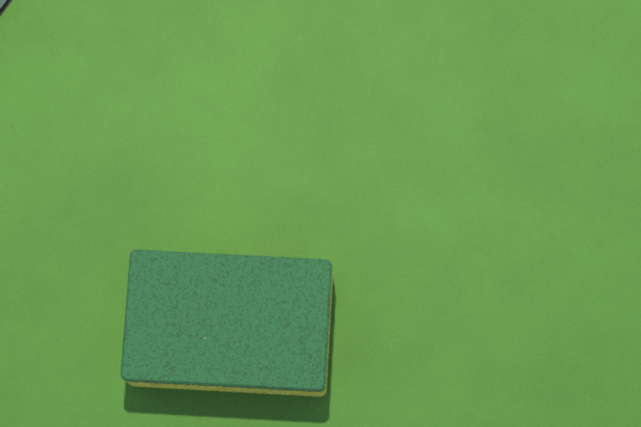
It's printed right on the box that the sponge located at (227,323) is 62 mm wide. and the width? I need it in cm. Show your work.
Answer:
Actual size = 6.2 cm, as given
No estimate is needed, so the answer is 6.2 cm.
